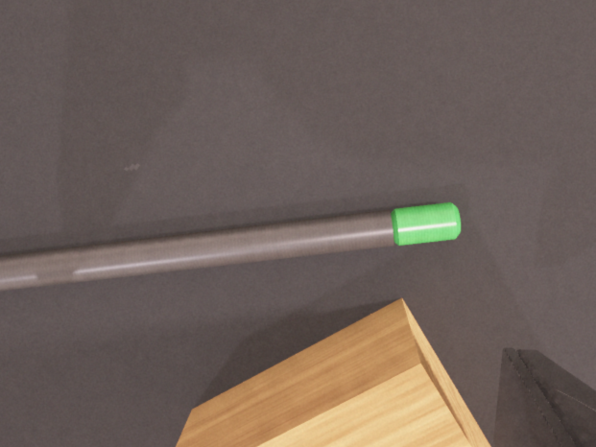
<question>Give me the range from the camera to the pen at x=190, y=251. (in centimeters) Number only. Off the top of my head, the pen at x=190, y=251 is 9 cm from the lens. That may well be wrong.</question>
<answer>11</answer>
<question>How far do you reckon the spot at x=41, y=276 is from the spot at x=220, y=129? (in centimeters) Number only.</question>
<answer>5</answer>
